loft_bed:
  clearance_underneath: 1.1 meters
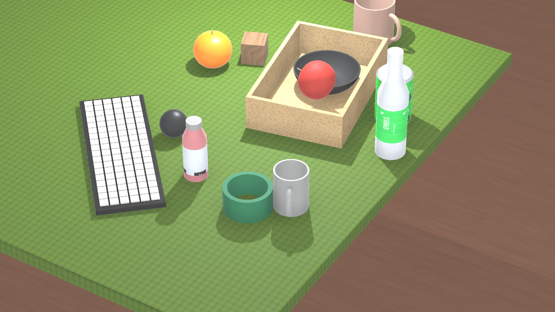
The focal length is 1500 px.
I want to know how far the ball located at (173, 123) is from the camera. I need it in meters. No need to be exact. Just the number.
2.9
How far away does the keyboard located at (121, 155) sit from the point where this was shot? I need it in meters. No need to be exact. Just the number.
2.9
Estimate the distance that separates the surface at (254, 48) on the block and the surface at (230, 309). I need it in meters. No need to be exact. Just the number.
0.8
